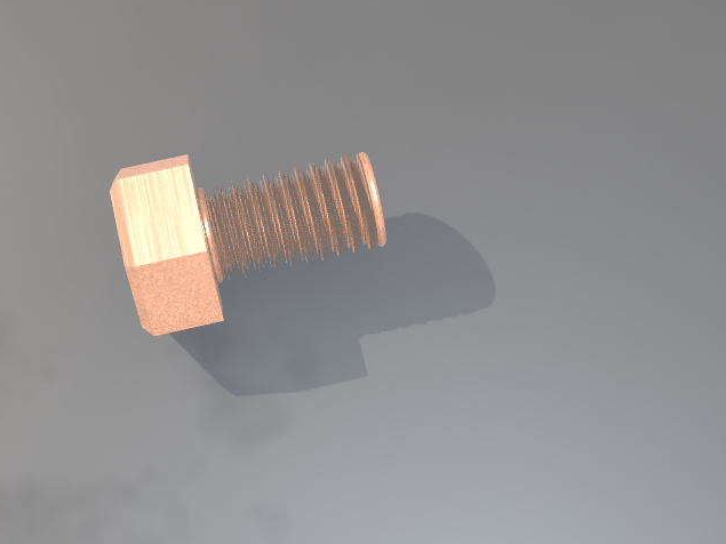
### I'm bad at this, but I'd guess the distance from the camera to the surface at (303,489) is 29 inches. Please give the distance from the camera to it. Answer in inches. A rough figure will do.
13

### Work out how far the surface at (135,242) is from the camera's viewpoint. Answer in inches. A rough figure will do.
12

